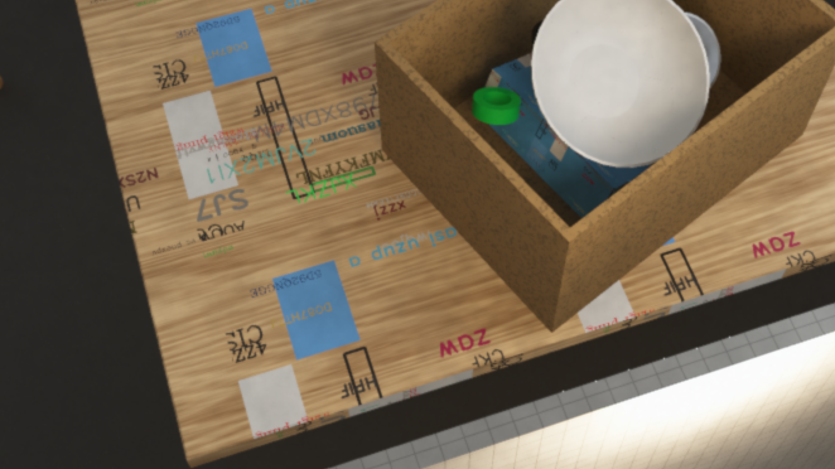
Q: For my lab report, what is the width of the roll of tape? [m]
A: About 0.05 meters across.
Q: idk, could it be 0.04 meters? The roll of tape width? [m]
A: My estimate is 0.05 meters.
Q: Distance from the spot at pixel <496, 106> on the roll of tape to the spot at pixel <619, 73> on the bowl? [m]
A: Around 0.14 meters, point to point.
